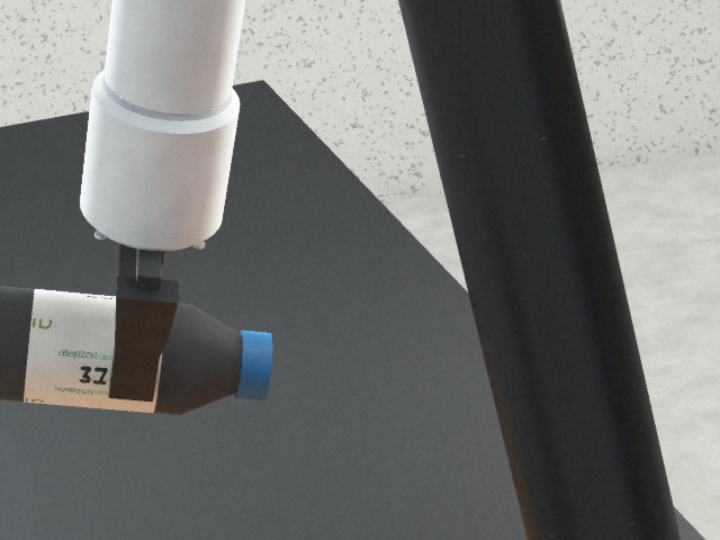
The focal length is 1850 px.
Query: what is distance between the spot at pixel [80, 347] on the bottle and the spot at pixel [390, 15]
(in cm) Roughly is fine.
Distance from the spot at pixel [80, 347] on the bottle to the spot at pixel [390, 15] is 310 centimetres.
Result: 310 centimetres.
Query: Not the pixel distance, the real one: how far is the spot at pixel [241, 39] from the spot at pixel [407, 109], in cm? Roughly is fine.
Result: 38 centimetres.
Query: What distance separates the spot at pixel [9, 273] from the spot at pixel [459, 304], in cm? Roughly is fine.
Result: 42 centimetres.
